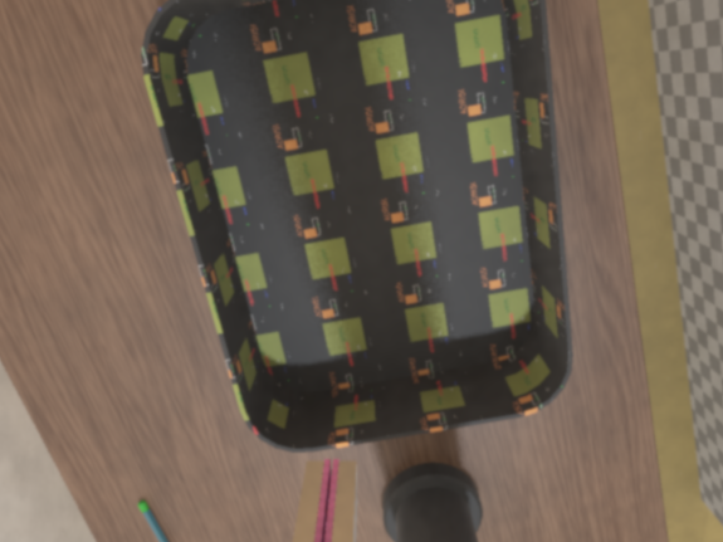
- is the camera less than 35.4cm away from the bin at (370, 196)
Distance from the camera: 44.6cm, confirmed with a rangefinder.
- no
